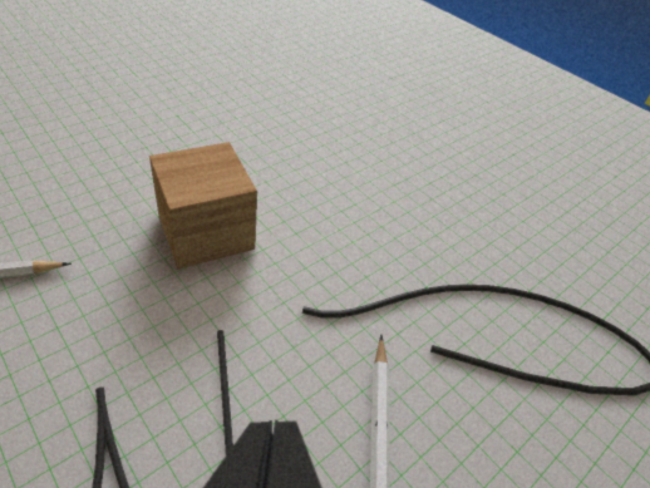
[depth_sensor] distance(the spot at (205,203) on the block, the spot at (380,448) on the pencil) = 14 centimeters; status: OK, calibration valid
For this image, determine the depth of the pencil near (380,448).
20.6 centimeters

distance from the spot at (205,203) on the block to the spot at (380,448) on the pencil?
14 centimeters

